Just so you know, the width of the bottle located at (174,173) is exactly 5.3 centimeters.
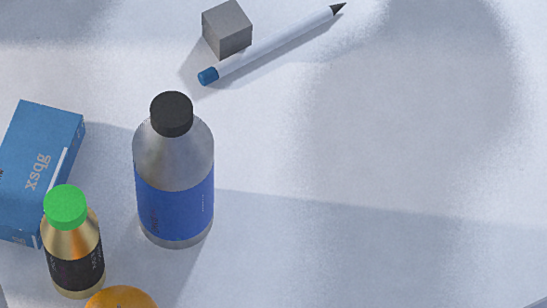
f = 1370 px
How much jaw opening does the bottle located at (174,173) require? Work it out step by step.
Actual size = 5.3 cm (given)
Answer: 5.3 cm
